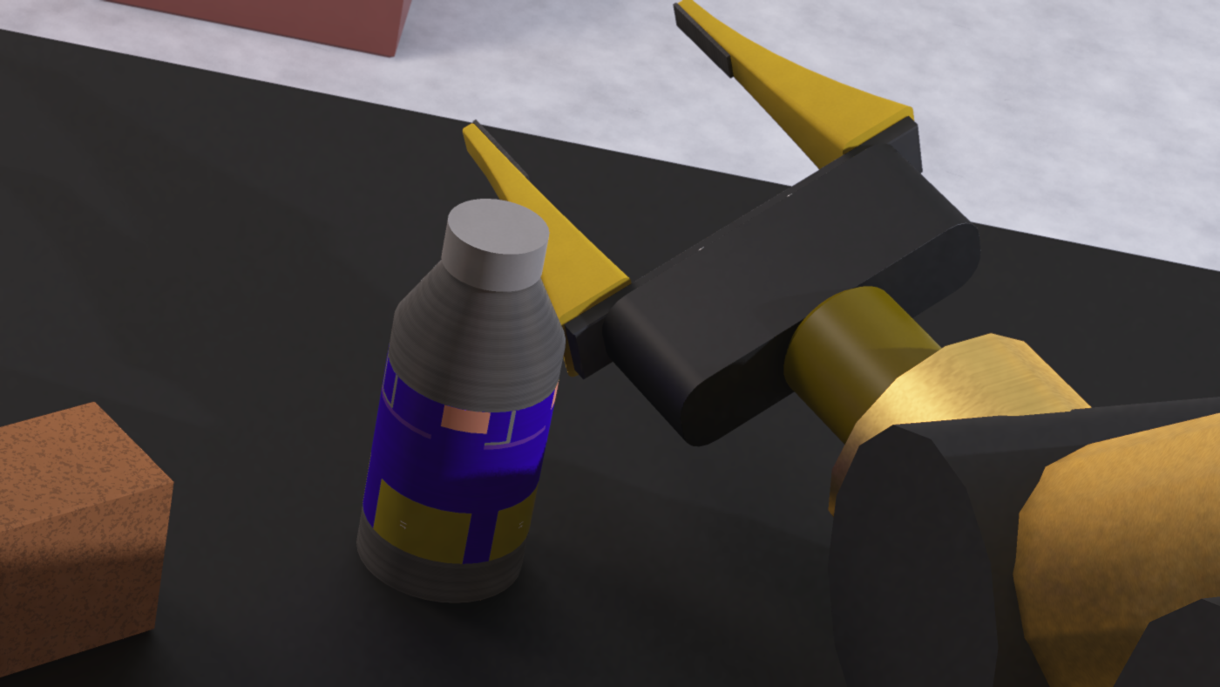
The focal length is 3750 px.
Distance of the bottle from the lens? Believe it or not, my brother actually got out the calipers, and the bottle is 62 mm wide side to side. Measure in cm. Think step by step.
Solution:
True size = 6.2 cm (as stated)
Edges: (382, 385), (551, 415)
Size in pixels = √((551 - 382)² + (415 - 385)²) = 172 px
Depth = focal length · true size / size in pixels = 3750 · 6.2 / 172 = 135.2 cm
